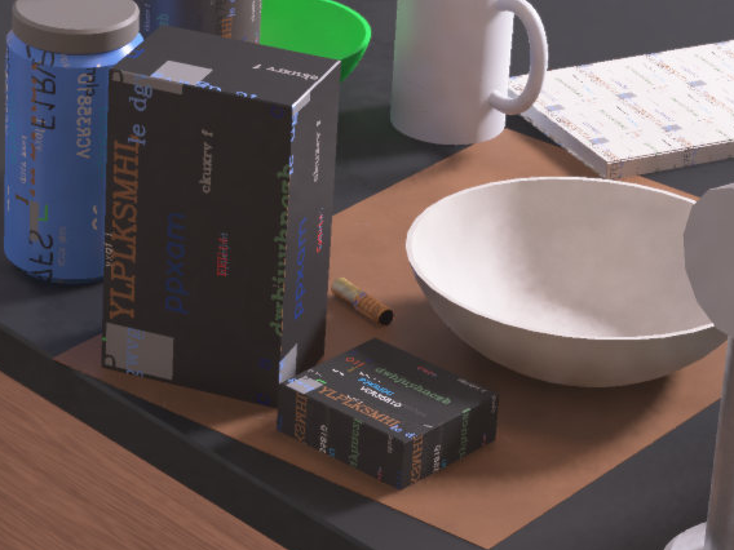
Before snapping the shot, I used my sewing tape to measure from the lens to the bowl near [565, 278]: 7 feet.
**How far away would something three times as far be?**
That comes to 21 feet.

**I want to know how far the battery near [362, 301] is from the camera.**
That's 7 feet.

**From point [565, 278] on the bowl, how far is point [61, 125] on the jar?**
I get 1 foot.

